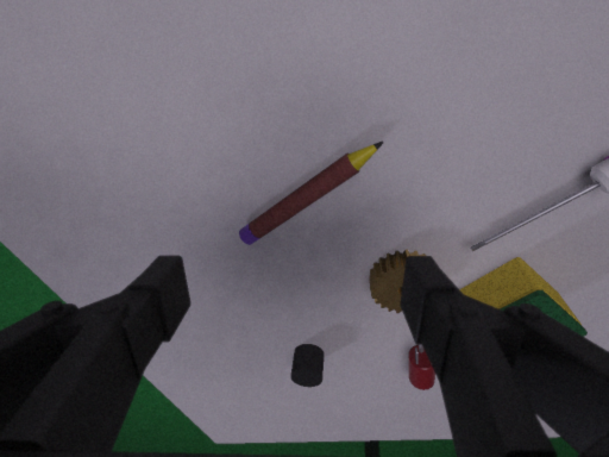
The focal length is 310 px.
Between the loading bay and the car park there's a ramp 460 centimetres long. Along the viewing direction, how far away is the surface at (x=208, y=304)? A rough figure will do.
31 centimetres
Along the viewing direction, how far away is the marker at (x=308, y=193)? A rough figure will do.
21 centimetres
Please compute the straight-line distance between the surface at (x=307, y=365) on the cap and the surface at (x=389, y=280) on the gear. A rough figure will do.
13 centimetres
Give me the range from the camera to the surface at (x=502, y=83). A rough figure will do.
17 centimetres
